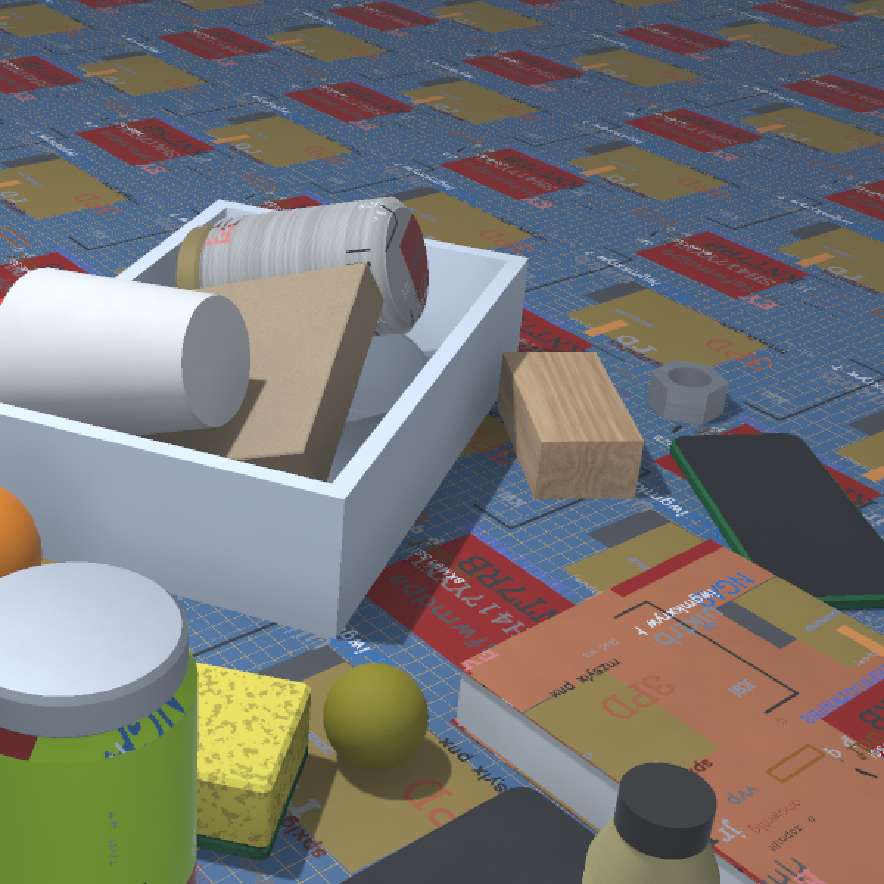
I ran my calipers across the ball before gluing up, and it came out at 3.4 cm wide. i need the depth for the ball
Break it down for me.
Actual span ~ 3.4 cm (your figure)
Opposite edges: (323, 716), (428, 716)
Apparent span = 428 - 323 = 105 px
Focal length ~ 1600 px
Distance = focal length * actual span / apparent span = 1600 * 3.4 / 105 = 51.8 cm
